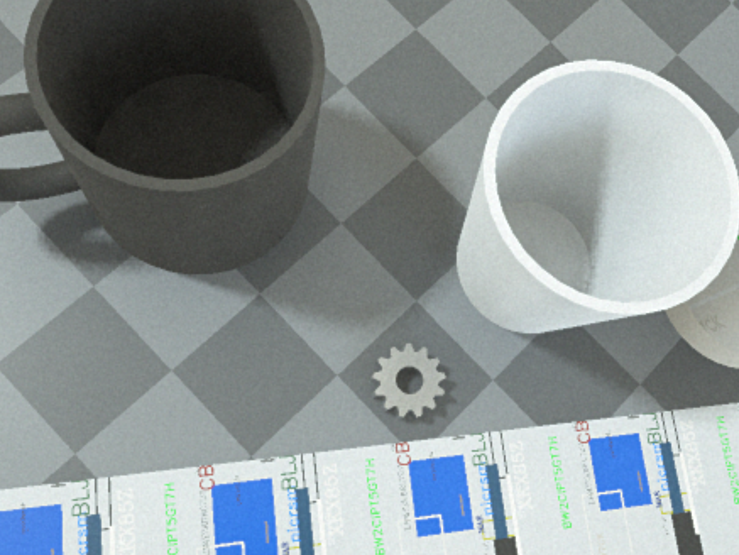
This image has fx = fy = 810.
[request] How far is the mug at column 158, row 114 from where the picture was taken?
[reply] 280 mm
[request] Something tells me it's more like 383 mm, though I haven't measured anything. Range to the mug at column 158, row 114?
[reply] 280 mm
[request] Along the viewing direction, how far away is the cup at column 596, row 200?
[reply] 273 mm
